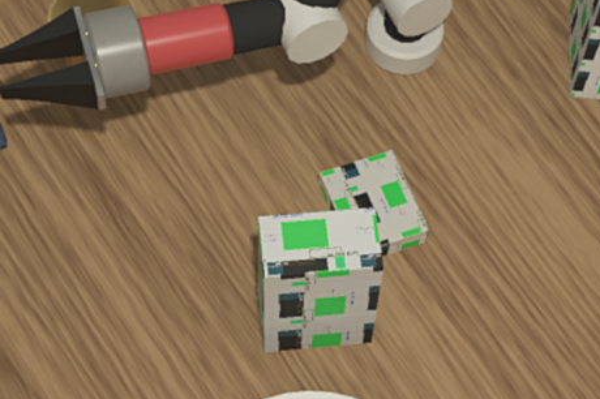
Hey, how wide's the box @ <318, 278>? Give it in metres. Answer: roughly 0.1 m
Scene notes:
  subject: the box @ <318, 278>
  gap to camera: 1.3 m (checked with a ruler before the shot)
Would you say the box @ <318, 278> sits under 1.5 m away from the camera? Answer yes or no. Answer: yes
